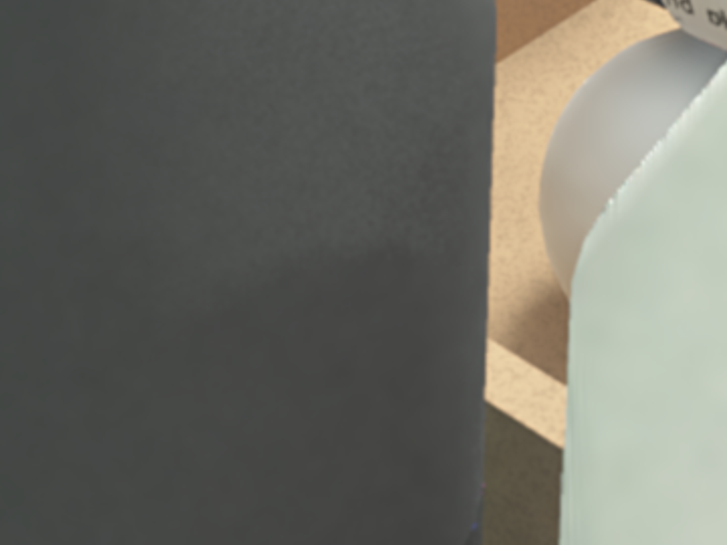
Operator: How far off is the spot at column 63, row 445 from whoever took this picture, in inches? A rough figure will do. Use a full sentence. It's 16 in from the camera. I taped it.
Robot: The range from the camera to the spot at column 63, row 445 is 16 in.
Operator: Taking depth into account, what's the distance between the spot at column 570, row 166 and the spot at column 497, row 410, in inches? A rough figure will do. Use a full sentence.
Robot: The straight-line distance between the spot at column 570, row 166 and the spot at column 497, row 410 is 5 in.
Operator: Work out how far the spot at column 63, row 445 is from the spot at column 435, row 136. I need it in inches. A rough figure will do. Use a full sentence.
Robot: From the spot at column 63, row 445 to the spot at column 435, row 136 it is 2 in.
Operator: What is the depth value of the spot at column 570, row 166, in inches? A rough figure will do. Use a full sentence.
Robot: In camera coordinates, the spot at column 570, row 166 has a depth of 24 in.
